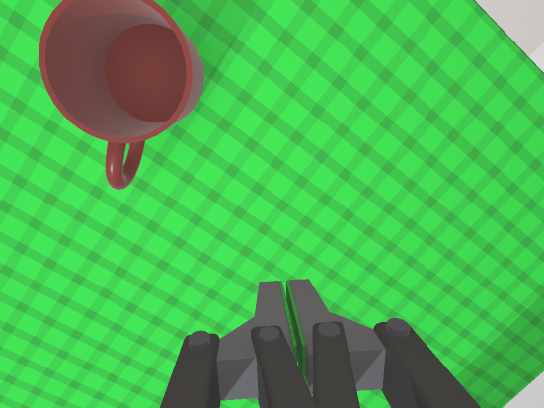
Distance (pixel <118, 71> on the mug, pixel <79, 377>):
28 cm
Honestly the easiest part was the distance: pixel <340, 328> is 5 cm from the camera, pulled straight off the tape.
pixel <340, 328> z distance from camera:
5 cm
